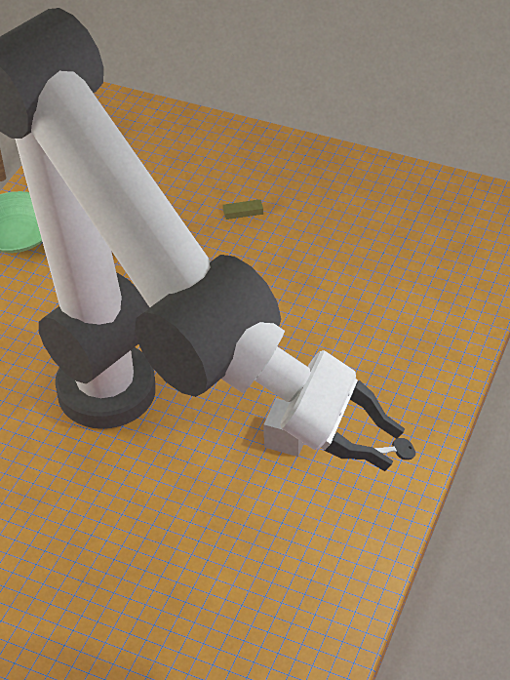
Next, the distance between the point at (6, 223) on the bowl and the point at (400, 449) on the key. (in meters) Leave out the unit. 0.92
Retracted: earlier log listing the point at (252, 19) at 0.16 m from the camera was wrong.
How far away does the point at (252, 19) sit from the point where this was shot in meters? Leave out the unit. 4.05
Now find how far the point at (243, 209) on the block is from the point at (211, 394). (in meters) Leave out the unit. 0.38
